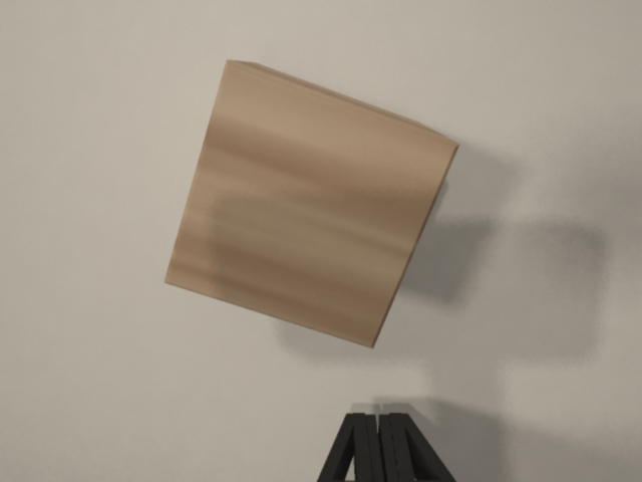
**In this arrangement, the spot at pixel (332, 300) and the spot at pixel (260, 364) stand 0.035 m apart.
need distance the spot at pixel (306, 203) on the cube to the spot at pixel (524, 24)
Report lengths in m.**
0.043 m

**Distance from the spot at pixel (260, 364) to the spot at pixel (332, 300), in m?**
0.035 m

